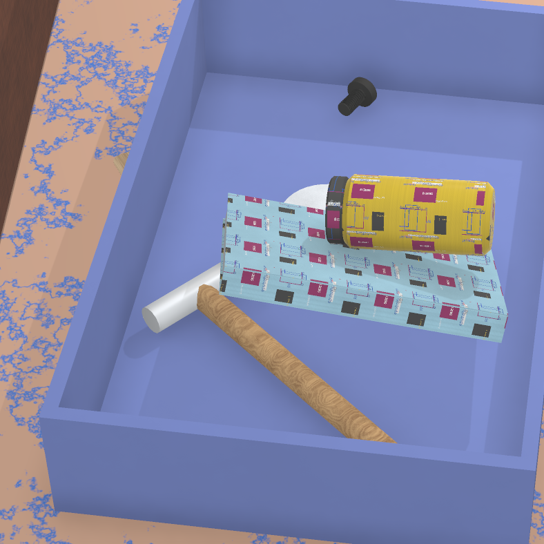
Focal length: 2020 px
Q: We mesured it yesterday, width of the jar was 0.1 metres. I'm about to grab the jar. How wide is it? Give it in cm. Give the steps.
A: Actual size = 10.0 cm, as given
There's nothing to calculate: the width is 10.0 cm.
